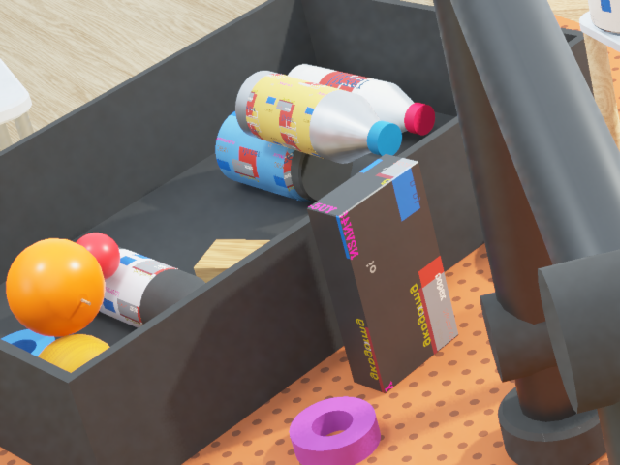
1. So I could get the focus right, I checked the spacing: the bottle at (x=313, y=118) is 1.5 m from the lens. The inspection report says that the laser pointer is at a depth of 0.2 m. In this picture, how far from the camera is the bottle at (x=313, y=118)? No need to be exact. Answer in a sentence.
That's 1.5 m.
